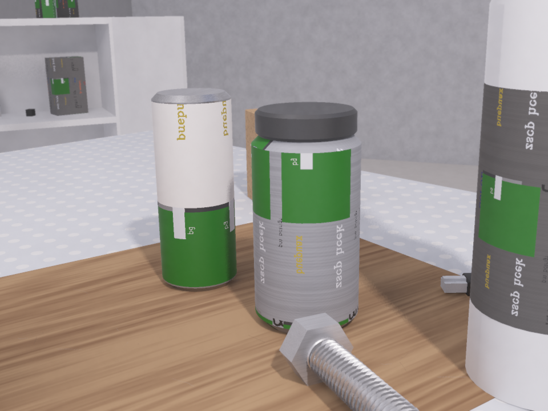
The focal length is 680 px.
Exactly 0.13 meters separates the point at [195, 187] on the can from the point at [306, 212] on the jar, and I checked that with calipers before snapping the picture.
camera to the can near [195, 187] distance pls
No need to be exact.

Around 0.59 meters.

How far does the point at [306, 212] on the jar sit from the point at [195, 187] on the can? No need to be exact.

0.13 meters.

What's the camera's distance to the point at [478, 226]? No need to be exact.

Around 0.44 meters.

